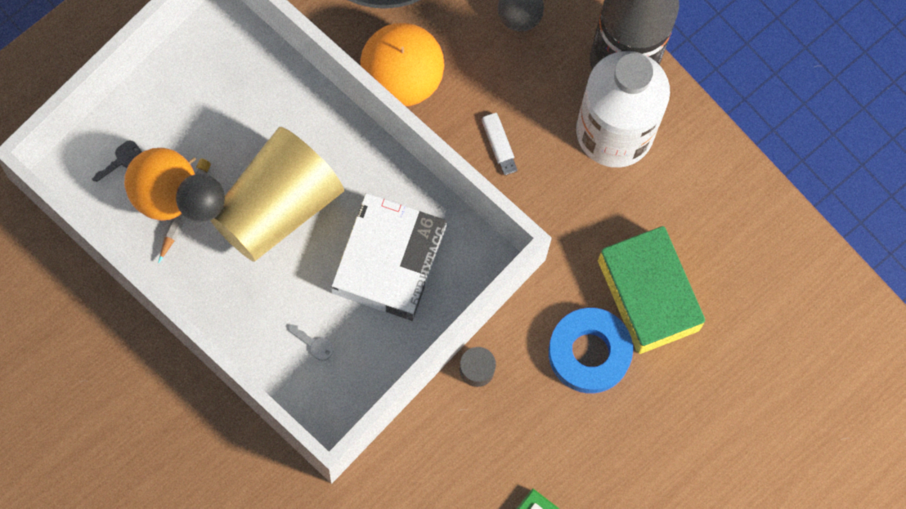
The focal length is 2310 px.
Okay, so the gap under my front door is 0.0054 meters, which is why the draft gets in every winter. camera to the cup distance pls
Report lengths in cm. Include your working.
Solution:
Real span ≈ 6.4 cm
Opposite edges: (245, 170), (300, 225)
Span in pixels = sqrt((300 - 245)^2 + (225 - 170)^2) = 78 px
Depth = focal length * real span / span in pixels = 2310 * 6.4 / 78 = 189.5 cm
